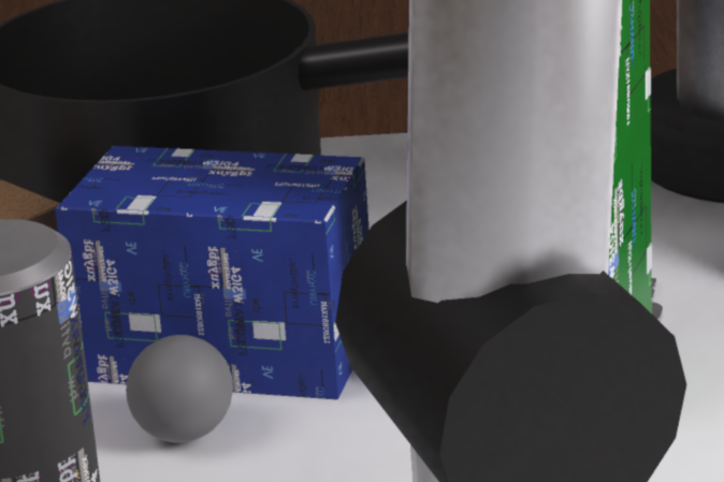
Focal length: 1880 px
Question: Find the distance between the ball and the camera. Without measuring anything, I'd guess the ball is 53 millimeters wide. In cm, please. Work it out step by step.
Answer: True span ≈ 4.2 cm
Opposite edges: (135, 359), (223, 417)
Span in pixels = √((223 − 135)² + (417 − 359)²) = 105 px
Distance = focal length × true span / span in pixels = 1880 × 4.2 / 105 = 75.2 cm
